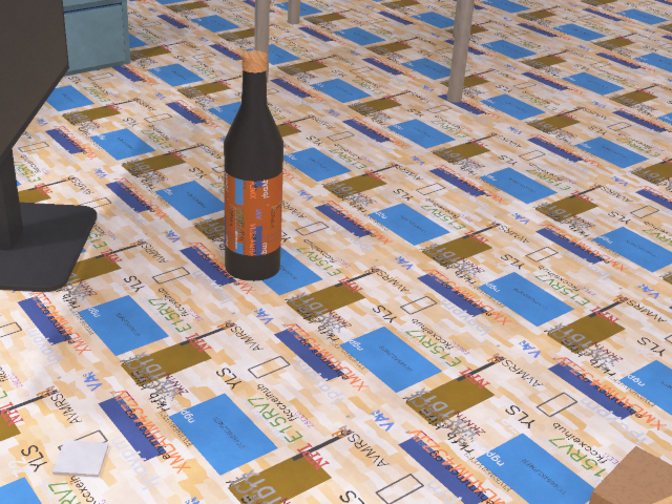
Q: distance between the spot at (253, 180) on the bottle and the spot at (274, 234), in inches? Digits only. 3.6
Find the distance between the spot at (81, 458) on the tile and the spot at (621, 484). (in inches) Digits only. 21.4
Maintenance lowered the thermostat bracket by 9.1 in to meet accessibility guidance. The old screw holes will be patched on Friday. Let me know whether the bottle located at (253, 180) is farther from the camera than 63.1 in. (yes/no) no
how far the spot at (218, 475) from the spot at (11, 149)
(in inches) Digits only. 21.4
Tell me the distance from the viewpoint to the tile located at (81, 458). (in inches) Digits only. 38.1
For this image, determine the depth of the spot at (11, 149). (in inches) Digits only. 48.5
